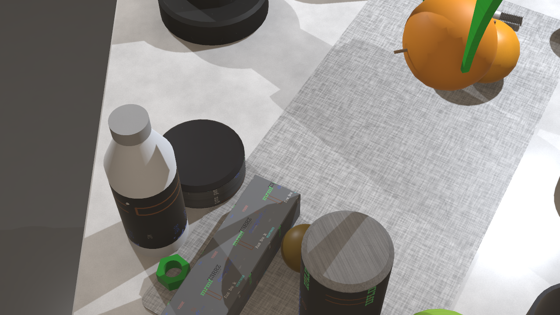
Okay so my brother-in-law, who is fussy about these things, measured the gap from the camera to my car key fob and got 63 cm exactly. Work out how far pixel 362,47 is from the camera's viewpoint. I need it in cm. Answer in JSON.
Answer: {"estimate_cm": 79.8}
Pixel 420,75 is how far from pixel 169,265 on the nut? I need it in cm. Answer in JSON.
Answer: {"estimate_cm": 26.8}
